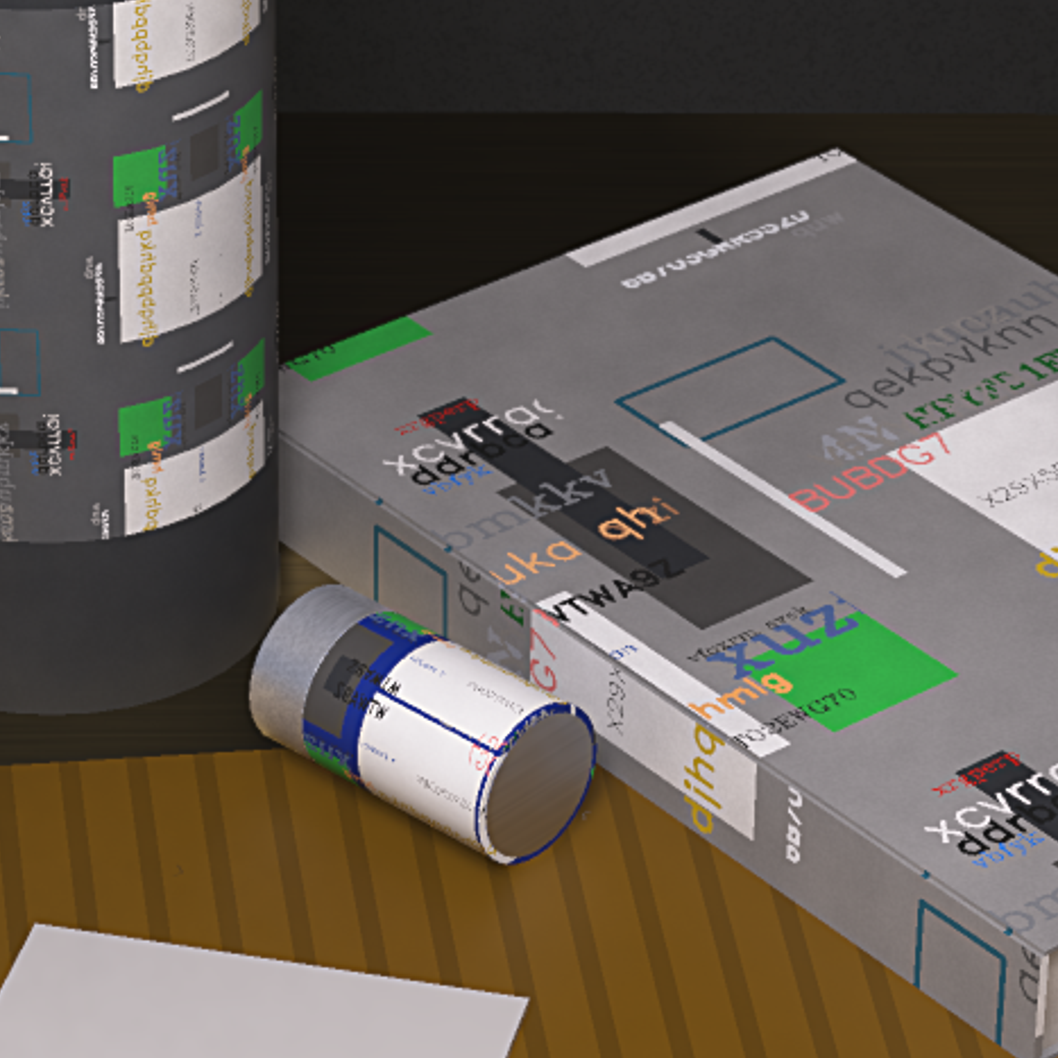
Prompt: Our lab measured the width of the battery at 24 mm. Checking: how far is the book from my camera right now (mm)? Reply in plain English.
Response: The book sits 902 mm from the camera.

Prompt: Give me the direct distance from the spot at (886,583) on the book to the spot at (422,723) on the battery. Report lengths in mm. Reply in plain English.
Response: In the real scene, the spot at (886,583) on the book and the spot at (422,723) on the battery are separated by 78 mm, point to point.

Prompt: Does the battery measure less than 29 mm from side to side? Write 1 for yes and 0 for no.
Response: 1

